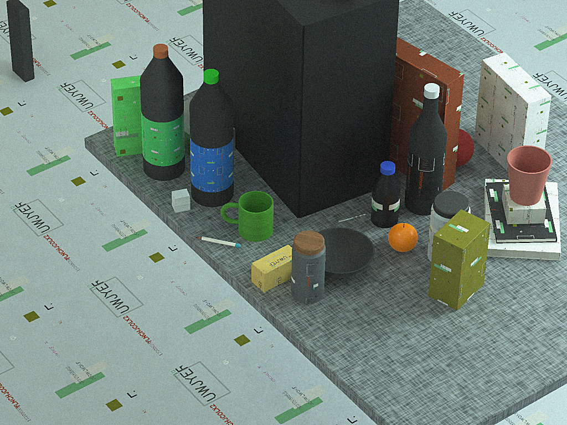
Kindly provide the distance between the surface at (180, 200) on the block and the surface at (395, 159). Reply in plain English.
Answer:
roughly 47 cm
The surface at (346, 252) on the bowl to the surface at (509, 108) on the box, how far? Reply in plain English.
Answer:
Estimated: 46 cm.
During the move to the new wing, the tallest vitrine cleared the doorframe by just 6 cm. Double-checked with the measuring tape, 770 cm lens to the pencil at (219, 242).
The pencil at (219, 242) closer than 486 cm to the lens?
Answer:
No
